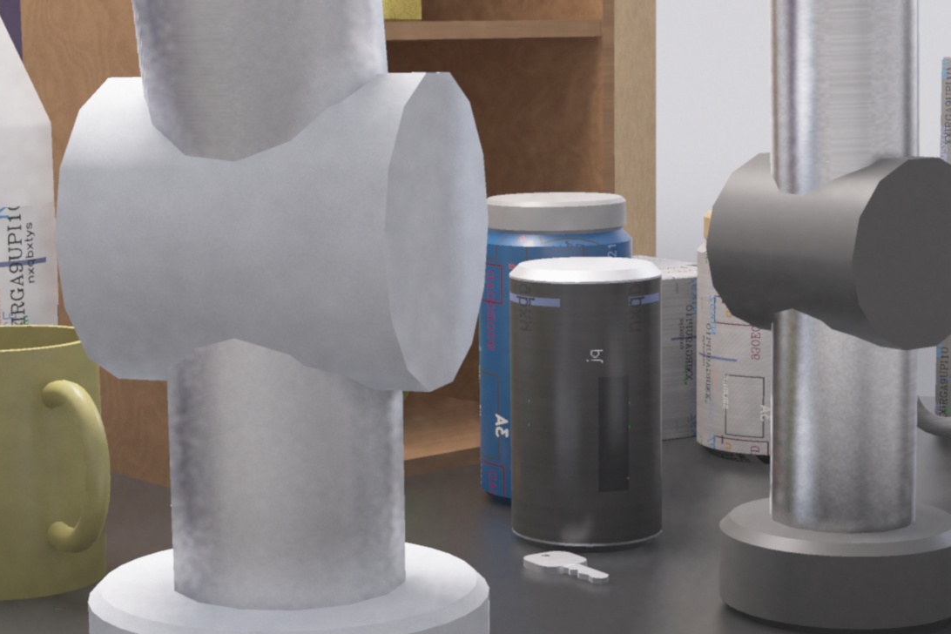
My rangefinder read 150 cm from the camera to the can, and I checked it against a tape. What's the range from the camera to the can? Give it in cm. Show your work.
Depth ≈ 150.0 cm (your figure)
No estimate is needed, so the answer is 150.0 cm.
